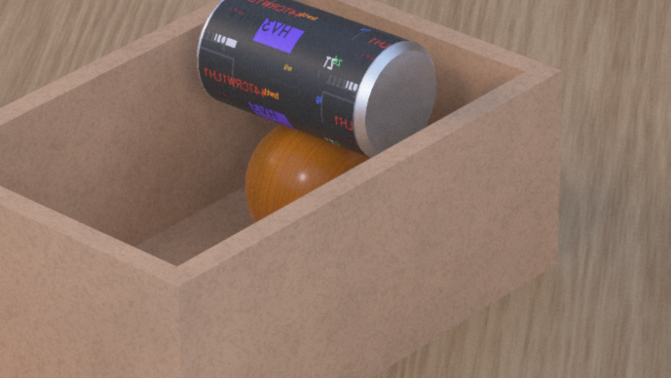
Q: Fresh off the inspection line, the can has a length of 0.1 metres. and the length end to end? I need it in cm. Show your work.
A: True size: about 10.0 cm (your figure)
No estimate is needed, so the answer is 10.0 cm.
